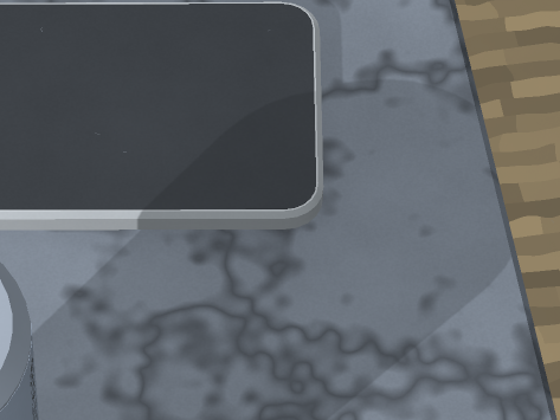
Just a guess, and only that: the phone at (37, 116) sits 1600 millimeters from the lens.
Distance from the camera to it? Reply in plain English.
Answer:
The range from the camera to the phone at (37, 116) is 965 millimeters.
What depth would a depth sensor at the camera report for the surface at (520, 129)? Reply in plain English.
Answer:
The surface at (520, 129) sits 2072 millimeters from the camera.
